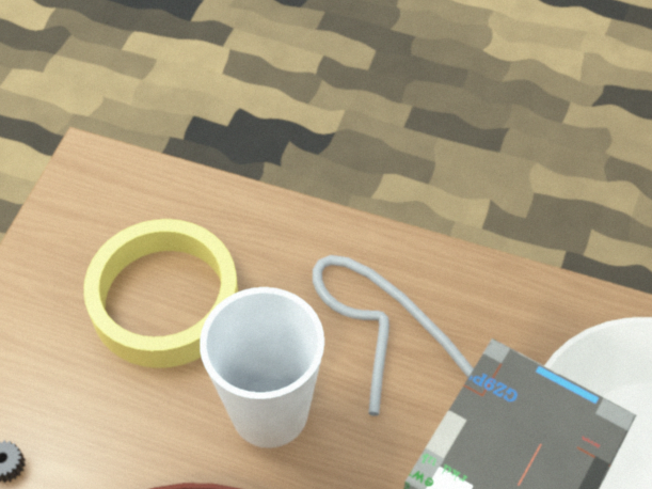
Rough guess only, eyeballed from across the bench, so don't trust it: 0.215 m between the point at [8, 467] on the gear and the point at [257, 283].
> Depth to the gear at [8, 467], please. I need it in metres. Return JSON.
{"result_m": 0.627}
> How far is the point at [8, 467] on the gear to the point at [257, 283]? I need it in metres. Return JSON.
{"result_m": 0.189}
